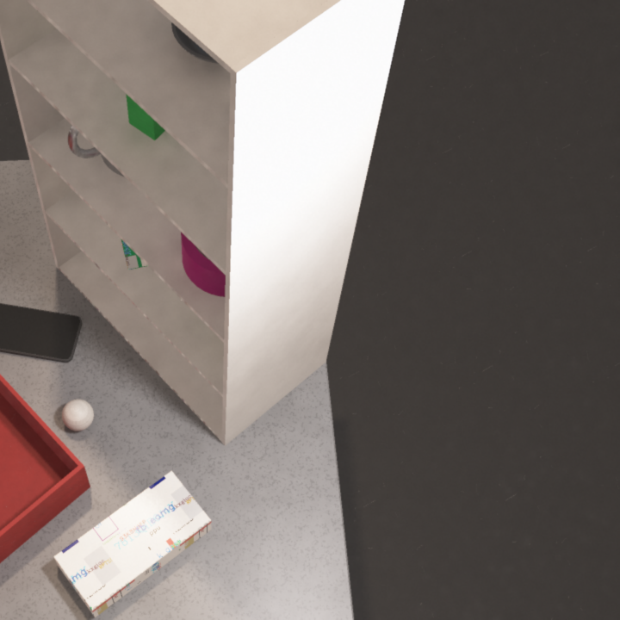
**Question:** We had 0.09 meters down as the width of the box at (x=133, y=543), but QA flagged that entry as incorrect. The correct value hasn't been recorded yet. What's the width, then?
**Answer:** Approx. 0.08 meters

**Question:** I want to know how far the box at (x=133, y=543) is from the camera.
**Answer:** Approx. 1.28 meters

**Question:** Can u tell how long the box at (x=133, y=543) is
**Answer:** Approx. 0.17 meters

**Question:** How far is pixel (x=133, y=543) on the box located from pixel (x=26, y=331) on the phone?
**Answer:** Approx. 0.33 meters

